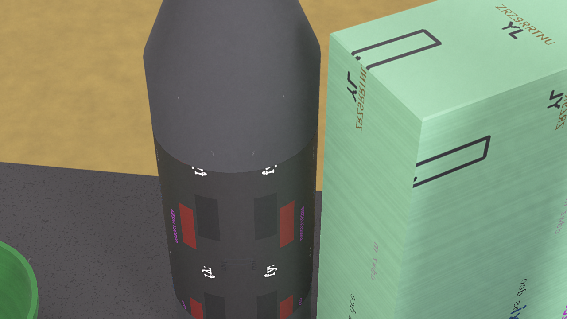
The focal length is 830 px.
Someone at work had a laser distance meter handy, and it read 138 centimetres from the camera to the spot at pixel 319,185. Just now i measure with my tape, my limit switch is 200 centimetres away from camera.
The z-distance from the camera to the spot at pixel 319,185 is 138 centimetres.
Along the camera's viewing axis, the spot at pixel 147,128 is 149 centimetres out.
